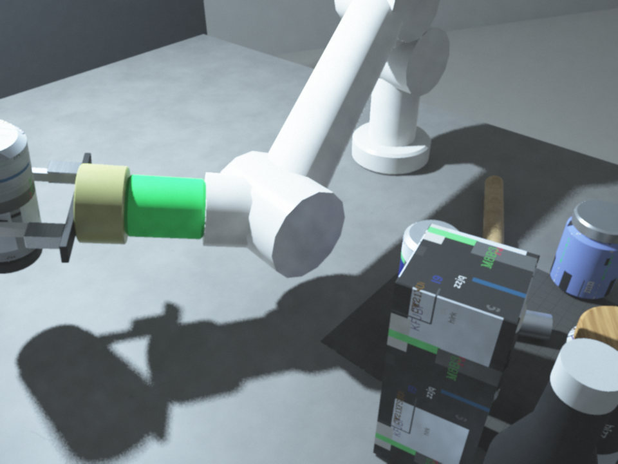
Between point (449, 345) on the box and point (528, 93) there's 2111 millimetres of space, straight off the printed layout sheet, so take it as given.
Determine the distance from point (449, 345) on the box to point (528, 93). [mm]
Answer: 2111 millimetres.
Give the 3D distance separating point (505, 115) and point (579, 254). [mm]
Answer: About 1669 millimetres.
